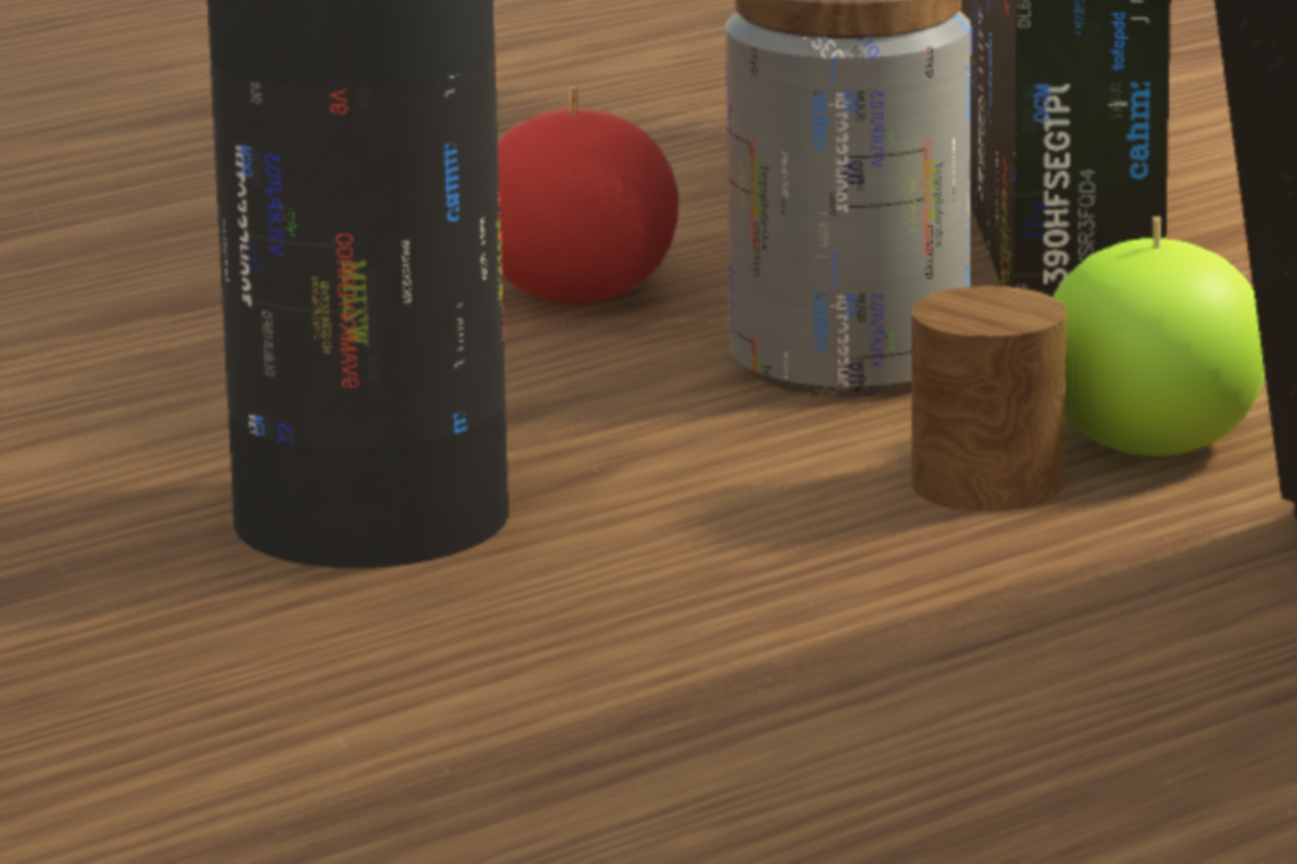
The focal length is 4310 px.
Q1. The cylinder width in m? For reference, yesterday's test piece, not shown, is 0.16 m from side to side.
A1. roughly 0.05 m

